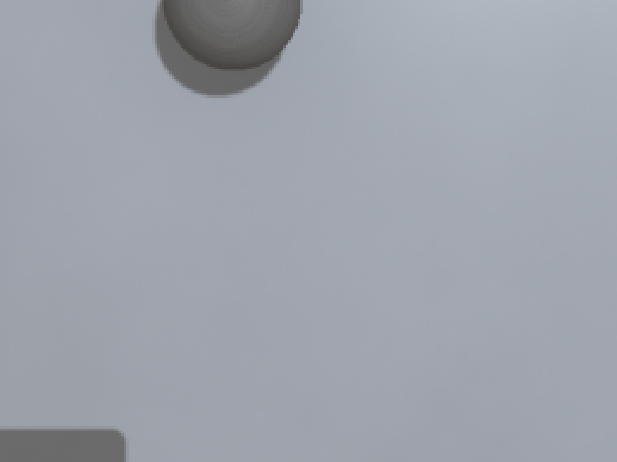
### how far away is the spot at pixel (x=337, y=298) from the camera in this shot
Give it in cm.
32.3 cm

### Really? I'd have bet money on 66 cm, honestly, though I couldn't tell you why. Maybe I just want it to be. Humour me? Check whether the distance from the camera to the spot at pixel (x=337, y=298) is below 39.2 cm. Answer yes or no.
Yes

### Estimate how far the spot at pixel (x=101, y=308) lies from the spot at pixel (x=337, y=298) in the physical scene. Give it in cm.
7.7 cm

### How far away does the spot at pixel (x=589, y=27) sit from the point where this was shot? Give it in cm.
30.9 cm

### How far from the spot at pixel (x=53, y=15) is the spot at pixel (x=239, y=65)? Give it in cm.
6.7 cm

